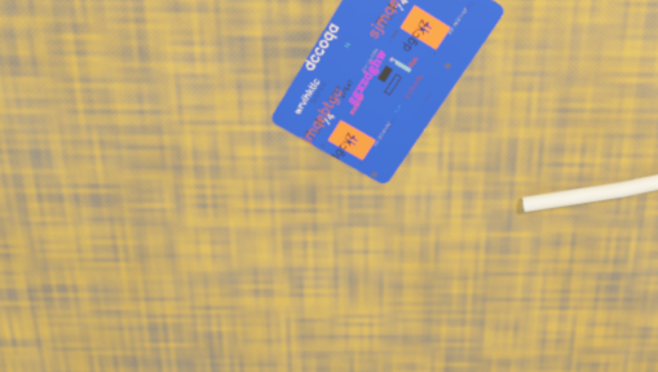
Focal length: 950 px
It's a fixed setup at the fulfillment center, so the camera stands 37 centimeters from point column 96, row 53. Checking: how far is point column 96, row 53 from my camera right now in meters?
0.37m

